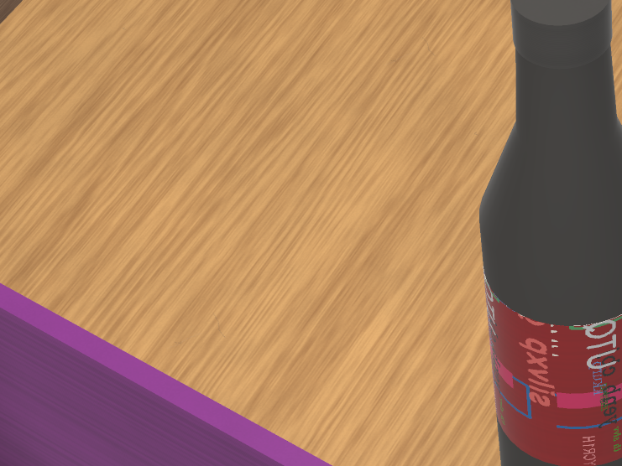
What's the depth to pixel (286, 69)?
38.6 inches.
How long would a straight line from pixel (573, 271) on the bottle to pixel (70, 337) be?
6.6 inches.
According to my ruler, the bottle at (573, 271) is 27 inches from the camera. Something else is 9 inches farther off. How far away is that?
36 inches.
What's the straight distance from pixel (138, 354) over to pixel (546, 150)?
10.3 inches.
